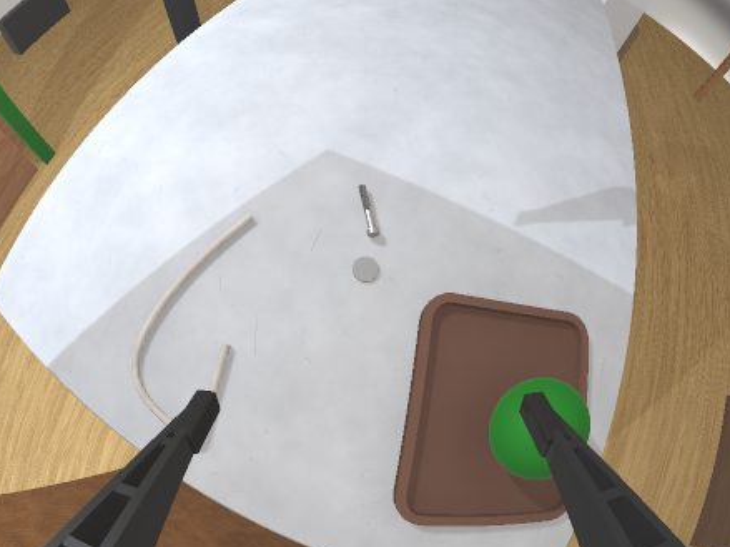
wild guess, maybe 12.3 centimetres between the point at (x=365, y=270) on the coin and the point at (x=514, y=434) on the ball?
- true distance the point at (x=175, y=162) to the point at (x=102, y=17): 260.4 centimetres
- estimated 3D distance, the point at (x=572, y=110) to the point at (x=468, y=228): 24.3 centimetres
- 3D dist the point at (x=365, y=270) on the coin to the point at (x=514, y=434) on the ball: 14.9 centimetres
